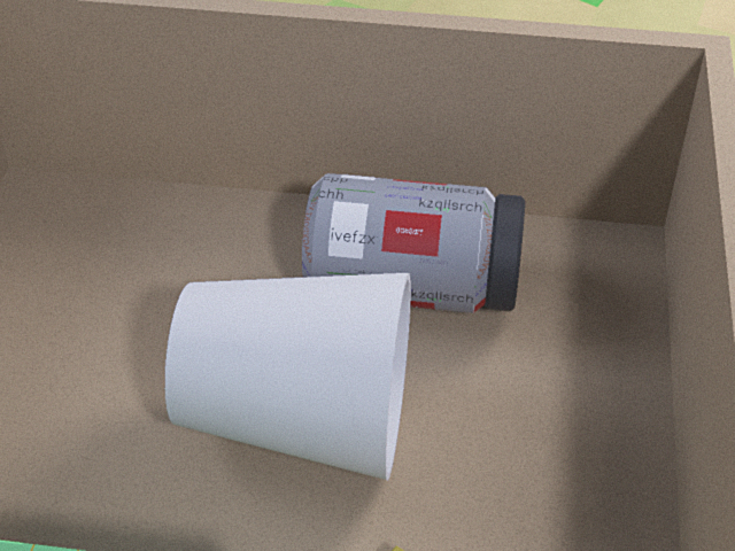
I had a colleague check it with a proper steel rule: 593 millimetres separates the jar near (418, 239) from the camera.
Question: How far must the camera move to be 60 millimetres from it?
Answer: That comes to 533 millimetres.

